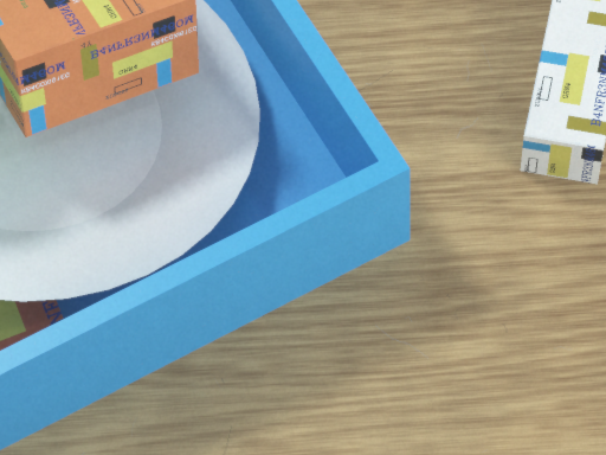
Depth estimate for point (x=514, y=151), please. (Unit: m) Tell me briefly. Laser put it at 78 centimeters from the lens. The range from the camera to point (x=514, y=151) is 0.78 meters.
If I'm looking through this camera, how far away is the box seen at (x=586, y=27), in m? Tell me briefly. The z-distance from the camera to the box seen at (x=586, y=27) is 0.773 meters.
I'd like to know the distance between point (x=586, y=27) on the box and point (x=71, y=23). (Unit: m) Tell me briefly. The segment joining point (x=586, y=27) on the box and point (x=71, y=23) has a length of 0.212 meters.
